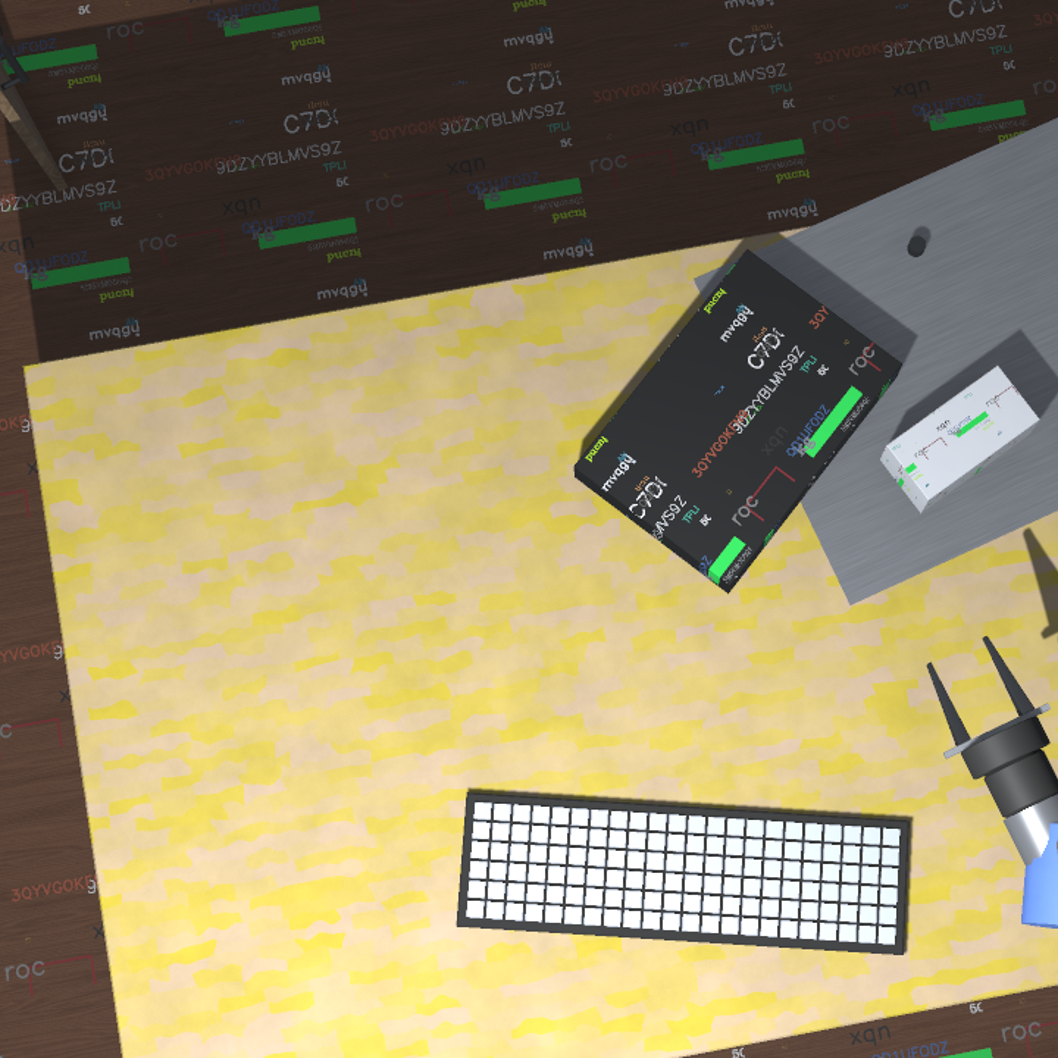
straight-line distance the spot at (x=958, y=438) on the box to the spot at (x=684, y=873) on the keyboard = 50 cm.
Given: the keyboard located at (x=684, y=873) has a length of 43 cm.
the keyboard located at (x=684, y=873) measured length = 43 cm.
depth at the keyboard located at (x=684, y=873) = 239 cm.
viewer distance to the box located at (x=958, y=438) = 242 cm.
